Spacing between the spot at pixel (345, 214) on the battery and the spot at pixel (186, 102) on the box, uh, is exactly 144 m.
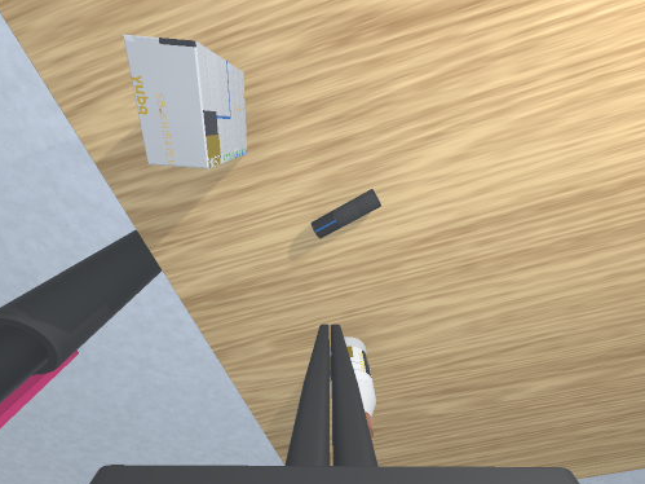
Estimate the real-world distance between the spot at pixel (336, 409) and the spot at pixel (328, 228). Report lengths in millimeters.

About 175 millimetres.

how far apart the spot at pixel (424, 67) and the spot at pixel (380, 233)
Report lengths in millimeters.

About 142 millimetres.

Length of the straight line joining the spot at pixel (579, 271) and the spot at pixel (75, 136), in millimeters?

About 1602 millimetres.

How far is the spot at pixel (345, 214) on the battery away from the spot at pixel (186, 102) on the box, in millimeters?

It looks closer to 144 millimetres, so I'd double-check that 144 m.

